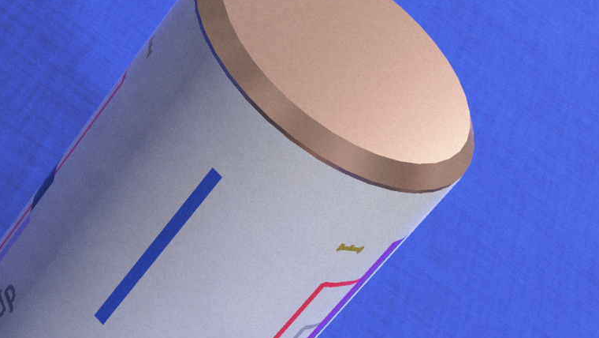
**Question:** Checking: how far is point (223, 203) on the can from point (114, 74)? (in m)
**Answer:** Somewhere around 0.168 m.

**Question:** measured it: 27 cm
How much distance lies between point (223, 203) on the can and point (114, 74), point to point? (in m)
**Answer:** The stated value is 0.27 m.

